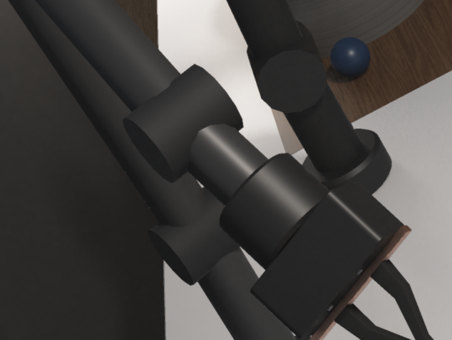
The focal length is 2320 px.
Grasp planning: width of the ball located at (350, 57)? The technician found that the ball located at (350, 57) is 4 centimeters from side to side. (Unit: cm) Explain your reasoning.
Real size ~ 4.0 cm (given)
There's nothing to calculate: the width is 4.0 cm.
